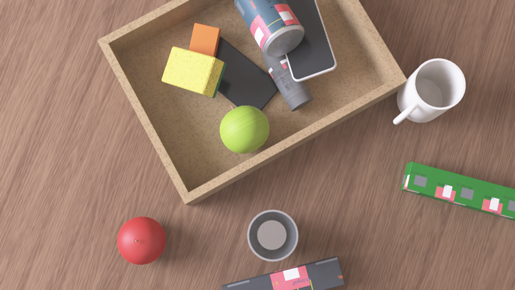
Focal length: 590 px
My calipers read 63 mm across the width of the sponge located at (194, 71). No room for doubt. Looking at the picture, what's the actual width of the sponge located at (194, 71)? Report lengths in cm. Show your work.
True size = 6.3 cm, as given
So the width is 6.3 cm.
